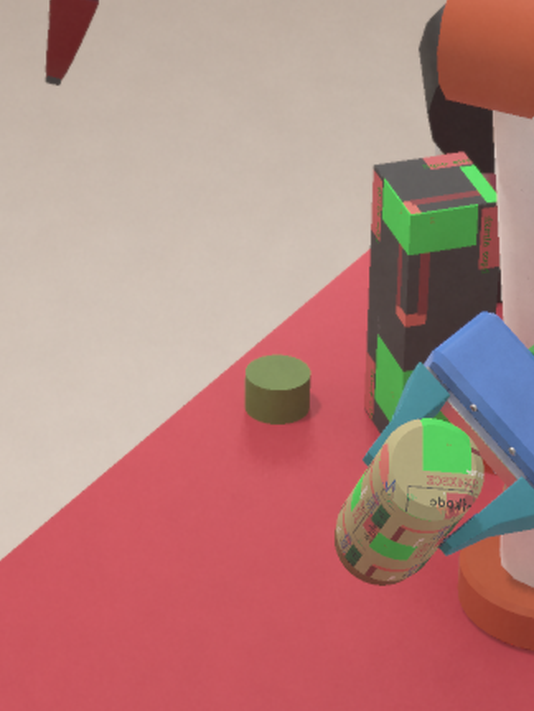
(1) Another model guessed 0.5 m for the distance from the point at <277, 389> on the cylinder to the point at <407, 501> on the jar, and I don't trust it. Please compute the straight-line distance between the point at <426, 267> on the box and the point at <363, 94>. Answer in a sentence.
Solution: It comes to 2.04 m.
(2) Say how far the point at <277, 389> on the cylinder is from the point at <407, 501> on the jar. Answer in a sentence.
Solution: It comes to 0.6 m.
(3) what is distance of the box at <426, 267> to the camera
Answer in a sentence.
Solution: It's roughly 2.24 m from the lens.
